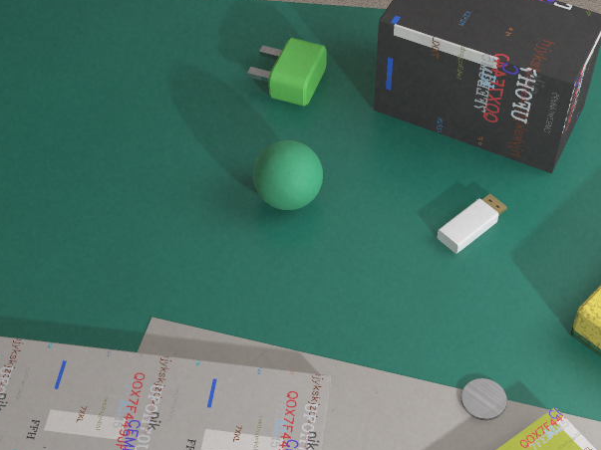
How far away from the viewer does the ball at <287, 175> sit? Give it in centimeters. 65 cm.
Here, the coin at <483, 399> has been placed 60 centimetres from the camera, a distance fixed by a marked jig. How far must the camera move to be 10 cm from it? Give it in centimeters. 50 cm.
